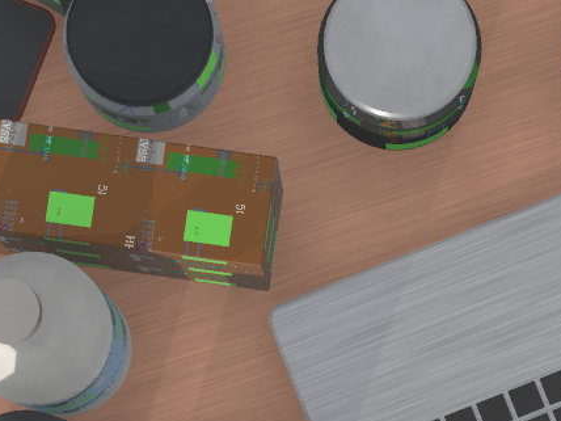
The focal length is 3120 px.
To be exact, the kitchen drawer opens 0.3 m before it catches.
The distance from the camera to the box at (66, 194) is 1.6 m.
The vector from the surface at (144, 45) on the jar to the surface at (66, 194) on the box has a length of 0.1 m.
